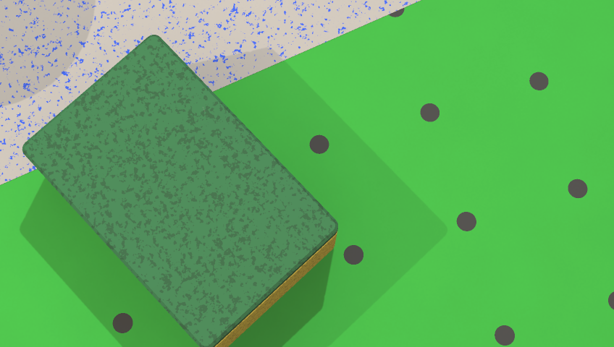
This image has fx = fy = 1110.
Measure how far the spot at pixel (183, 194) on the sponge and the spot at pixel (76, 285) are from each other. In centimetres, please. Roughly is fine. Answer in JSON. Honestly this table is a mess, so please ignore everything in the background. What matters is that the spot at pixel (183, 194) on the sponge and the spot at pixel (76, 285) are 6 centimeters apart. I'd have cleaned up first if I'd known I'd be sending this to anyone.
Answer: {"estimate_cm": 6}
